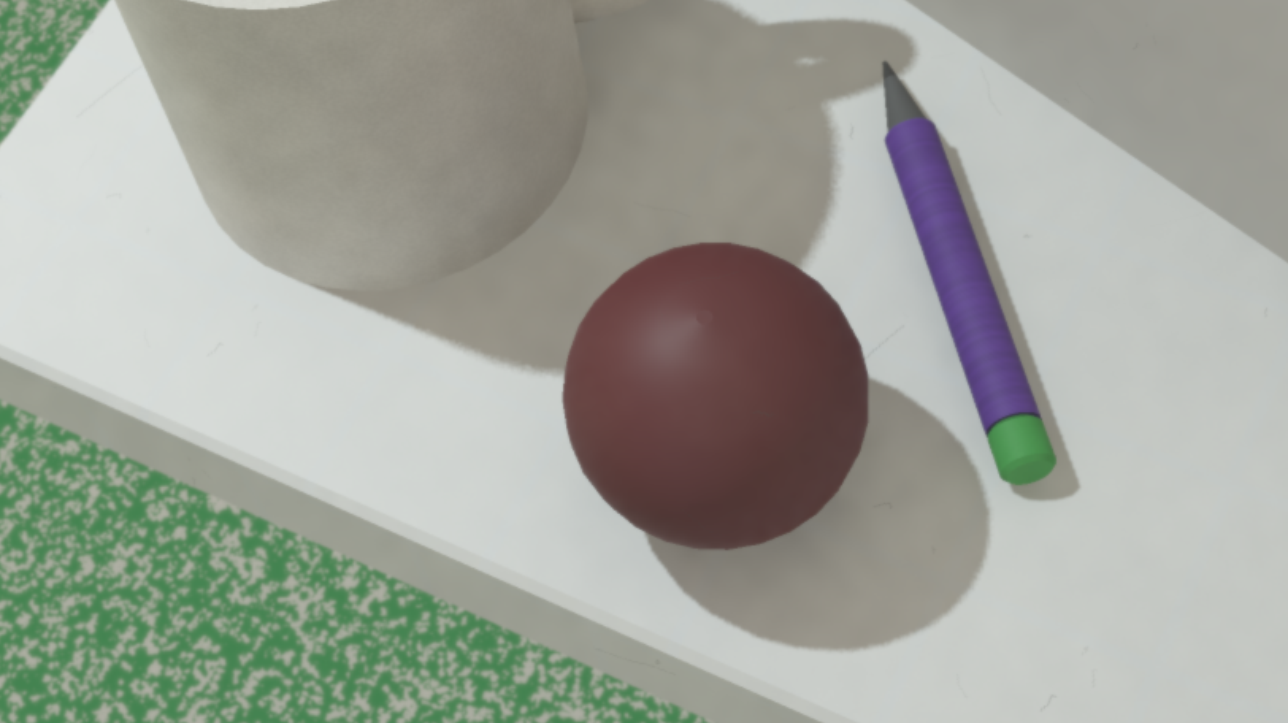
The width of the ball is 5.3 cm.
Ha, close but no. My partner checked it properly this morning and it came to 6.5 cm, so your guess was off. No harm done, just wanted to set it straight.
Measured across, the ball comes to 6.5 cm.
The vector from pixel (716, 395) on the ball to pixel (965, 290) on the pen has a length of 9.2 cm.
